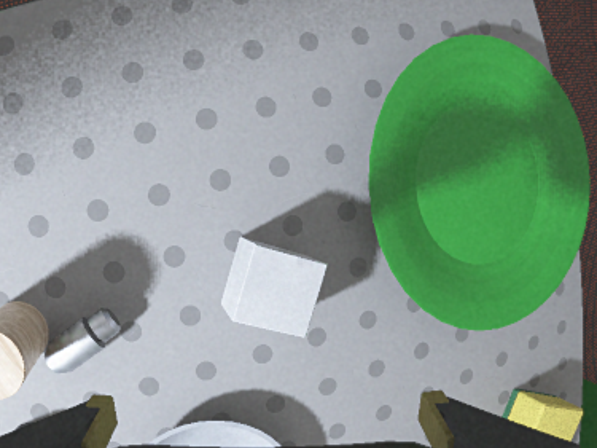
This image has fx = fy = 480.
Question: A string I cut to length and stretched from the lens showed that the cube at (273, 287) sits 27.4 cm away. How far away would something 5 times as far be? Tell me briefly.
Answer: Going by the figure you gave, it's 137 cm.

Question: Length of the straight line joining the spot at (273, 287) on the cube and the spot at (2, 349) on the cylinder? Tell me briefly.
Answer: It comes to 15.7 cm.

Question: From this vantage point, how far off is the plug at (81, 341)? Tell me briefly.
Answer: The camera is 26.3 cm from the plug at (81, 341).

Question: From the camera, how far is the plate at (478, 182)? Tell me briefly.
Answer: 36.4 cm.

